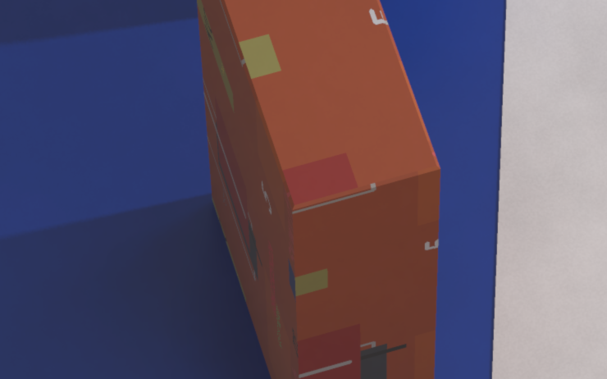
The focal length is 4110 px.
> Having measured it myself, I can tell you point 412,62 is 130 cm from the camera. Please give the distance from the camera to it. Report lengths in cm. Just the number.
130
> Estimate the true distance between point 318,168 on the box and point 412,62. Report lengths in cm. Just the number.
22
